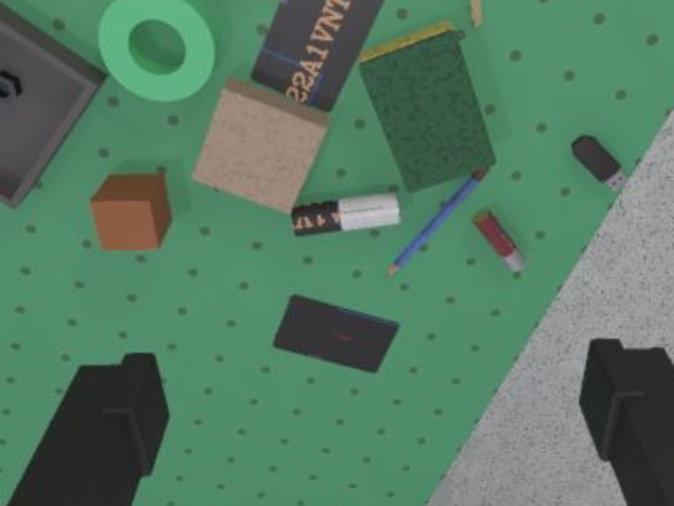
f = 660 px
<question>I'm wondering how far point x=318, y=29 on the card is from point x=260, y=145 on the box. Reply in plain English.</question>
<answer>A string stretched from point x=260, y=145 on the box to point x=318, y=29 on the card would measure 0.077 m.</answer>
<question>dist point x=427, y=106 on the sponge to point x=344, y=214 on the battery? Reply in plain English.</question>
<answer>From point x=427, y=106 on the sponge to point x=344, y=214 on the battery it is 0.092 m.</answer>
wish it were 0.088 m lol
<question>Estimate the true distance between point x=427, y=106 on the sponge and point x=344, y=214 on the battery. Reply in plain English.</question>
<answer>The straight-line distance between point x=427, y=106 on the sponge and point x=344, y=214 on the battery is 0.092 m.</answer>
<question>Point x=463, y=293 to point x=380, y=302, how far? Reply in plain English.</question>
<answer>The Euclidean distance from point x=463, y=293 to point x=380, y=302 measures 0.062 m.</answer>
